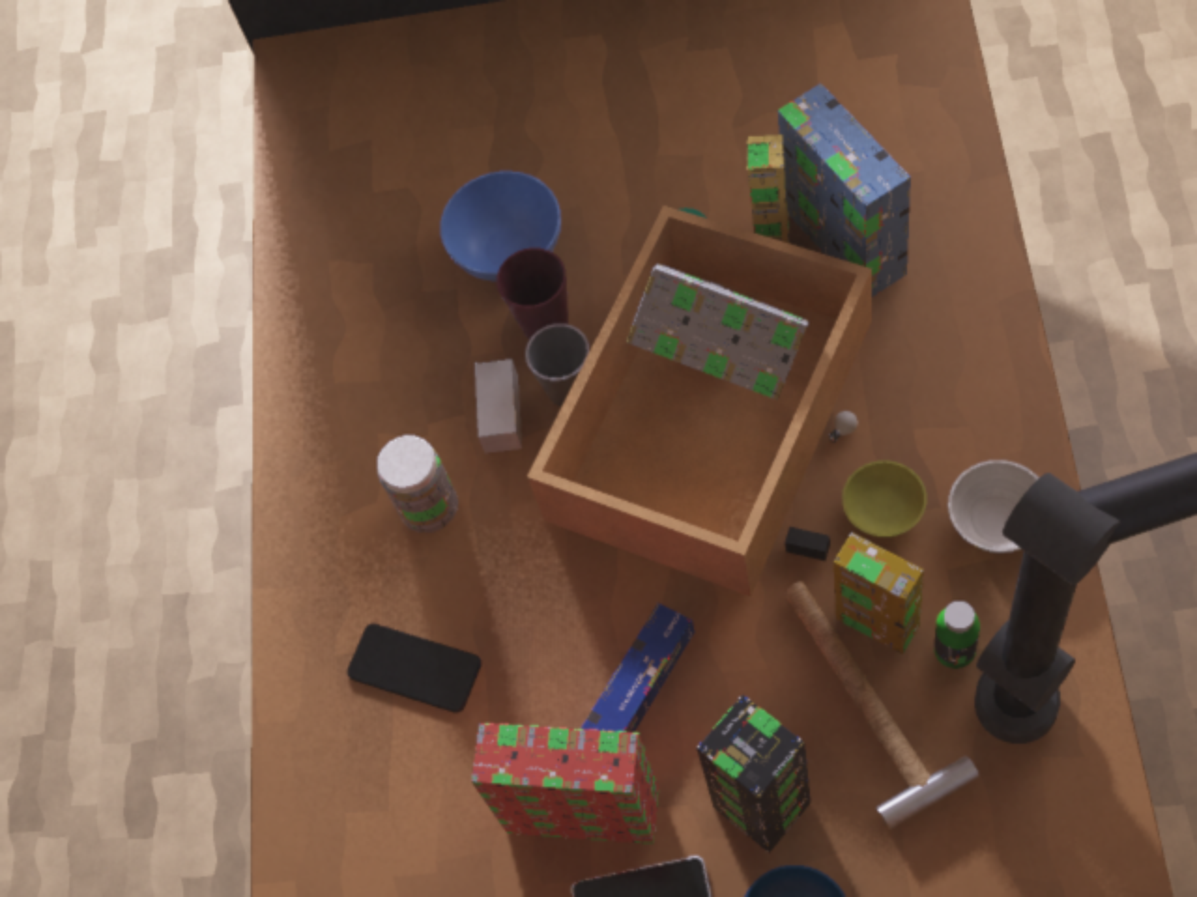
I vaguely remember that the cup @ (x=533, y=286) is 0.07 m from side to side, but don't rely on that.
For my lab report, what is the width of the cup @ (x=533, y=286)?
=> Just about 0.08 m.
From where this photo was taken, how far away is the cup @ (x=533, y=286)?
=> Close to 2.22 m.
